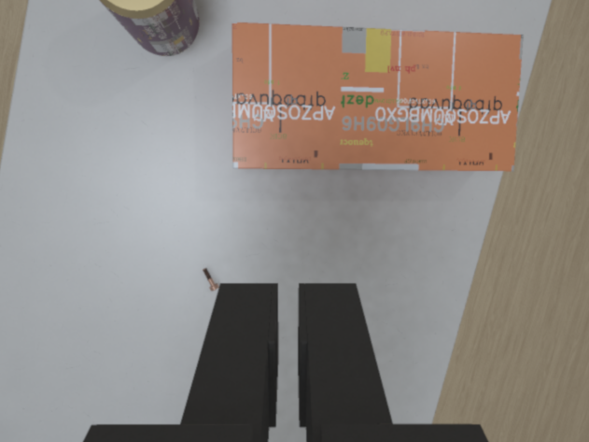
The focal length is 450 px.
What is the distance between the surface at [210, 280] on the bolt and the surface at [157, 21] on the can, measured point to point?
roughly 24.5 centimeters
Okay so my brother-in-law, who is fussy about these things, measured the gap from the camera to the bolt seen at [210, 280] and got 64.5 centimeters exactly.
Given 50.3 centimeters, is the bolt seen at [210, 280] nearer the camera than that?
no
